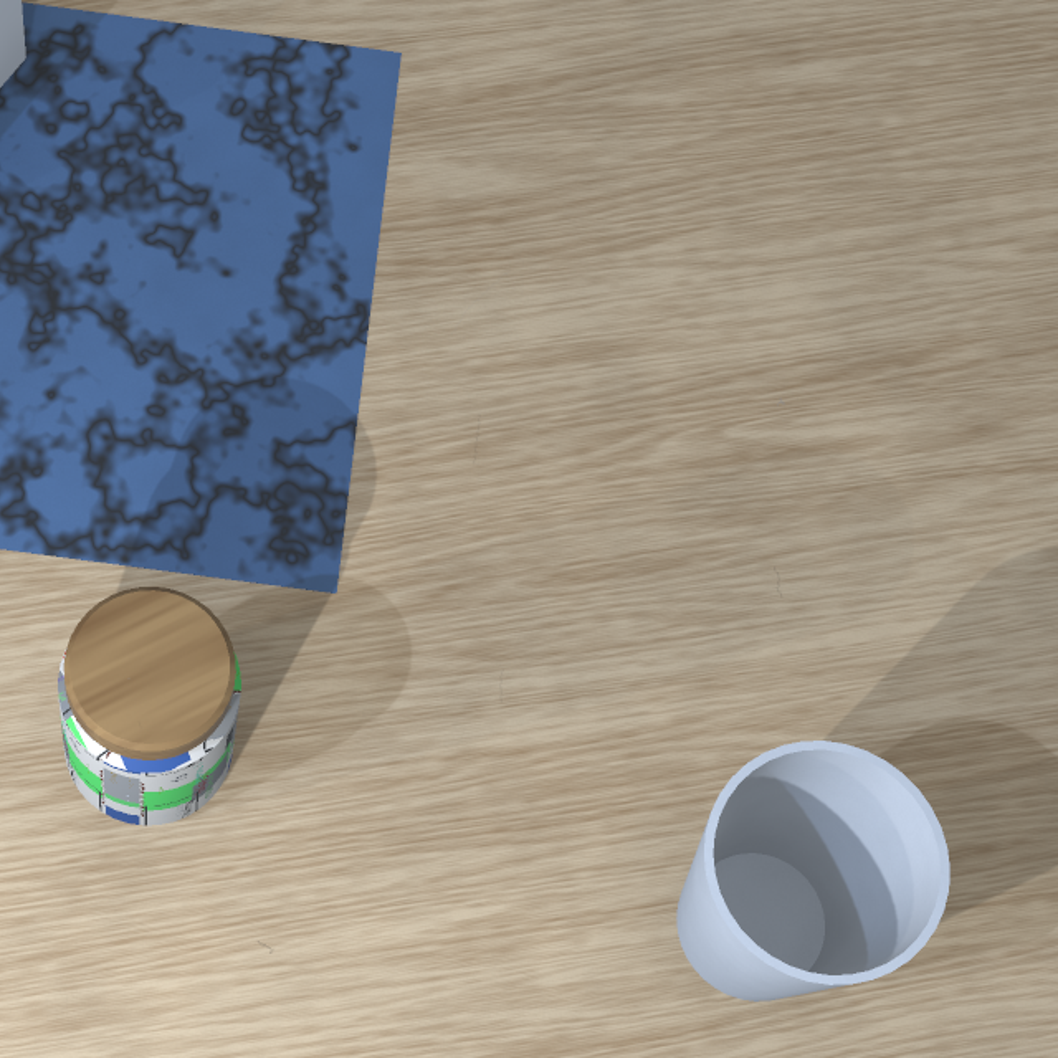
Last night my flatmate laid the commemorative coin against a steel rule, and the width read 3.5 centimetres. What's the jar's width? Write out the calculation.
Depth: about 81.9 cm
Edge pixels: (60, 705), (238, 705)
Apparent size = 238 - 60 = 178 px
Focal length: about 2550 px
Actual size = depth * apparent size / focal length = 81.9 * 178 / 2550 = 5.7 cm
